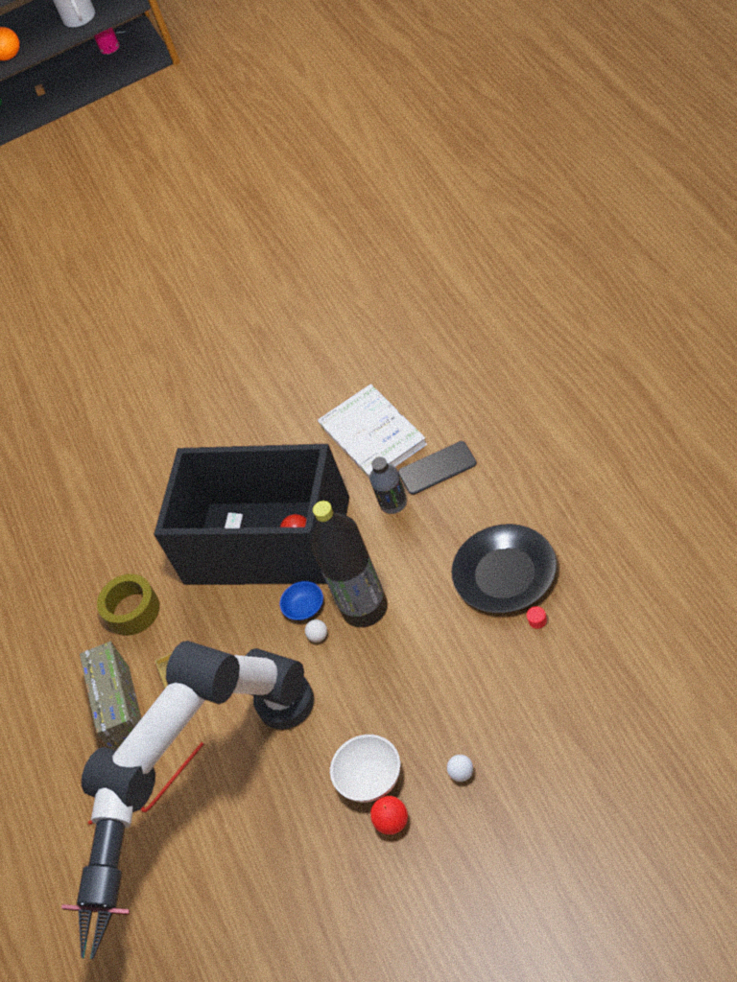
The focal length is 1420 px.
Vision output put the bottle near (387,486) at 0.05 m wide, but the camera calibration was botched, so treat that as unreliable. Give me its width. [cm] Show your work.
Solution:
Depth ≈ 264.5 cm
Edges: (373, 489), (401, 480)
Apparent size = √((401 - 373)² + (489 - 480)²) = 29 px
True size = depth · apparent size / focal length = 264.5 · 29 / 1420 = 5.4 cm
